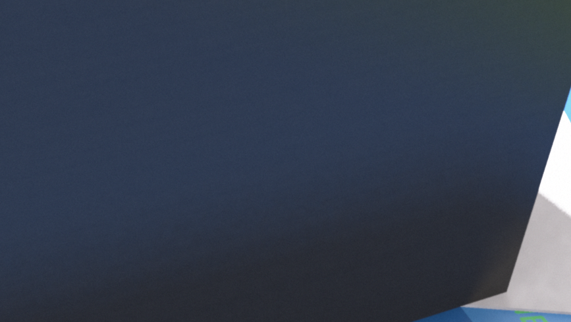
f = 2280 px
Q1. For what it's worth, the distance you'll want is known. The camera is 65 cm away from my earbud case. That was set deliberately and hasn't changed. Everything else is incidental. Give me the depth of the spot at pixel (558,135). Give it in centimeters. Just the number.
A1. 64.6

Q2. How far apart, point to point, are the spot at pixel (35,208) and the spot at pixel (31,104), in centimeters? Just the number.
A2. 2.5

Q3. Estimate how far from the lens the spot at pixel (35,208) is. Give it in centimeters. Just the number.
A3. 44.2

